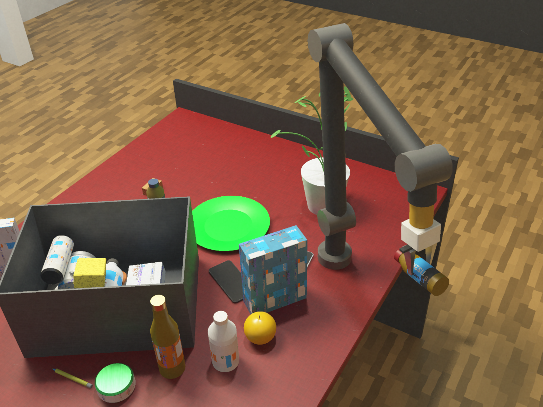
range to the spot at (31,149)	11.3 feet
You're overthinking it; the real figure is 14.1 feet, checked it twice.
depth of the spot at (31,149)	14.1 feet
